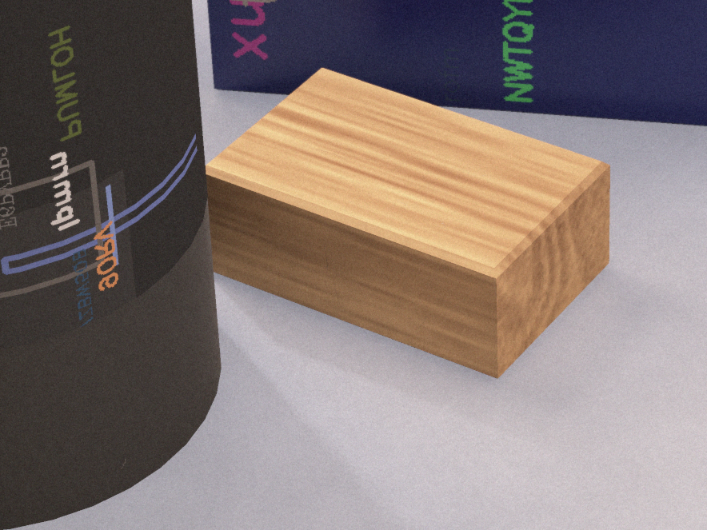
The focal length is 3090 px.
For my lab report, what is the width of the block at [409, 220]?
4.8 cm.

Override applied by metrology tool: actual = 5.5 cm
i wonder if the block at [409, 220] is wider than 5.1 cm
Yes.

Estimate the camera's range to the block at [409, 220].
66.5 cm.

